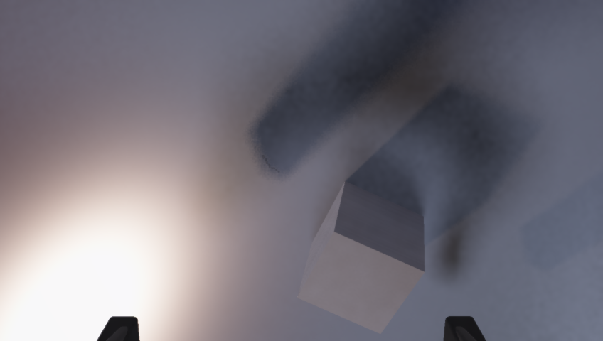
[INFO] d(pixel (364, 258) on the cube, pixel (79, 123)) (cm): 10
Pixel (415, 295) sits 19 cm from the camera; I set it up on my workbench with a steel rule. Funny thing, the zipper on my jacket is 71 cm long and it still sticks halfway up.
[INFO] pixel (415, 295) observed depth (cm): 19
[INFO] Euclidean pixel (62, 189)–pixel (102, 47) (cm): 6
